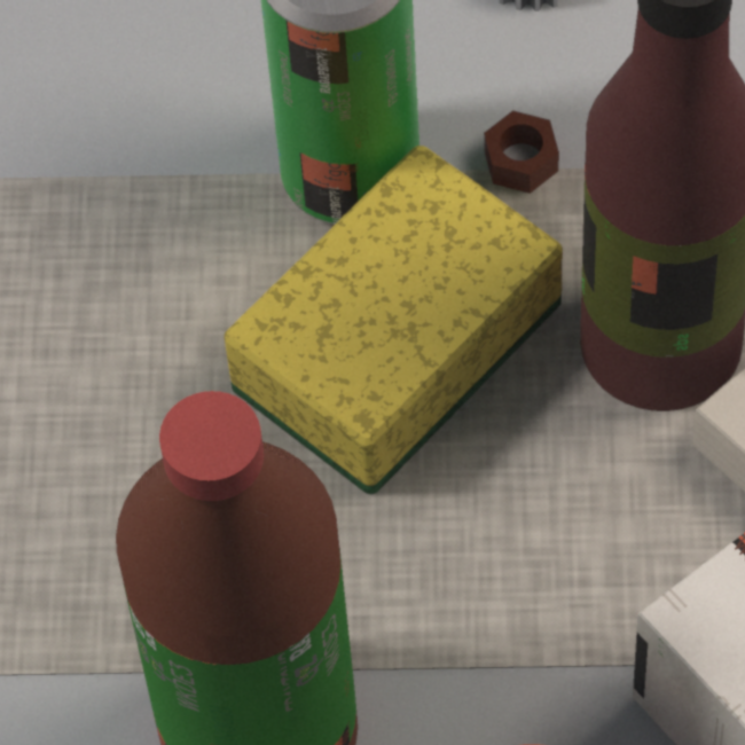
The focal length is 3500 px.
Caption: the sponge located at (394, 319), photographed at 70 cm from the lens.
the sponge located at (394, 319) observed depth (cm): 70
